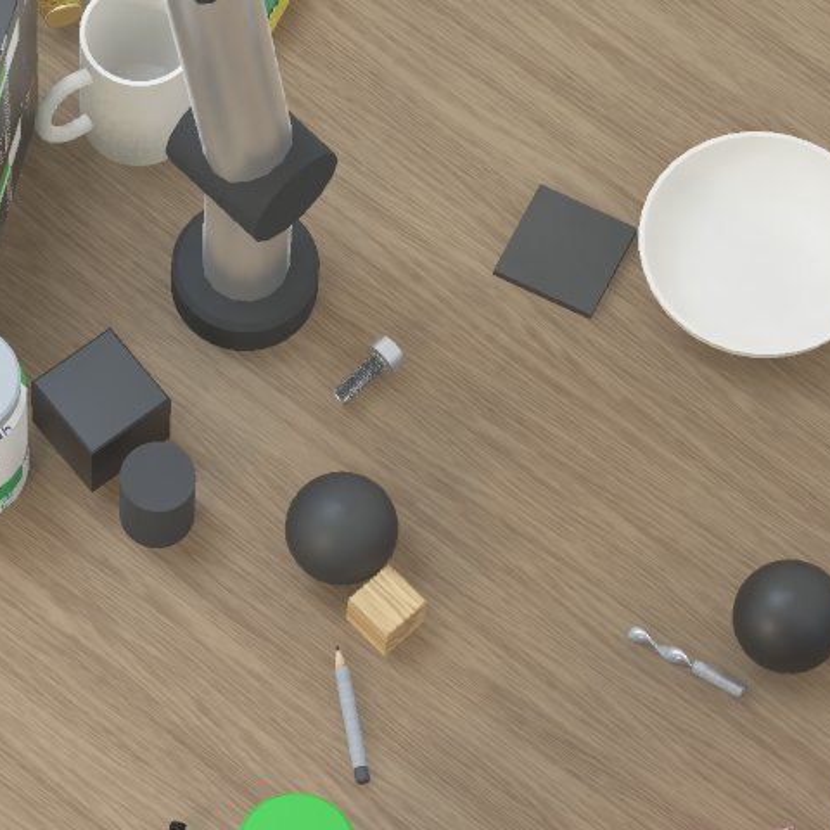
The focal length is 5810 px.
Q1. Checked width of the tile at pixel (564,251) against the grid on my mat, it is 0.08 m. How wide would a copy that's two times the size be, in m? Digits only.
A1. 0.16

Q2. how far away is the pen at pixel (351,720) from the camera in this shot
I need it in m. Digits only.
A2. 4.24

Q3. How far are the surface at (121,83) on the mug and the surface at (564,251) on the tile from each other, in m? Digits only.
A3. 0.37

